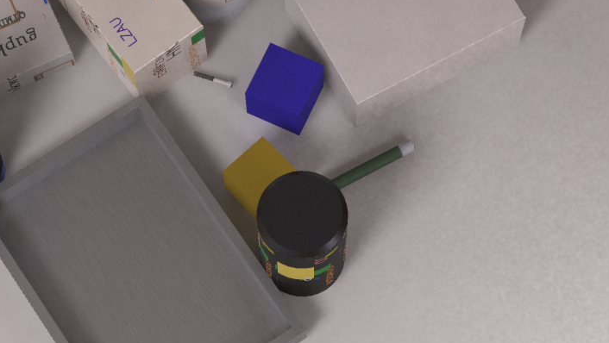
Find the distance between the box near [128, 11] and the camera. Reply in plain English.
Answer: The box near [128, 11] sits about 1.44 m away.
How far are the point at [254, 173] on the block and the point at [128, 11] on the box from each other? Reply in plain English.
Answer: Roughly 0.16 m in a straight line.
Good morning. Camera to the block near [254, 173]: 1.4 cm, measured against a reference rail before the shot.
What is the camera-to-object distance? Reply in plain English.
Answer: About 1.43 m, going by the photo. Is 1.4 cm a typo?
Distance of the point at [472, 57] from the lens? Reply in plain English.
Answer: Looks like 1.48 m.
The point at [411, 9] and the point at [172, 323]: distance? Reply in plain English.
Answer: Estimated: 0.31 m.
